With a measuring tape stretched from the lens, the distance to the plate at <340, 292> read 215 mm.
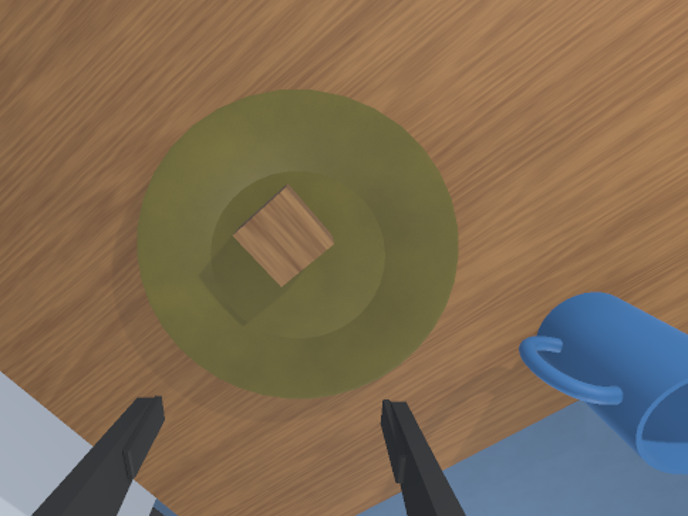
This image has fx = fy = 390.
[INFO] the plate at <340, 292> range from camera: 215 mm
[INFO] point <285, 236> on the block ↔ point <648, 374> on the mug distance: 164 mm
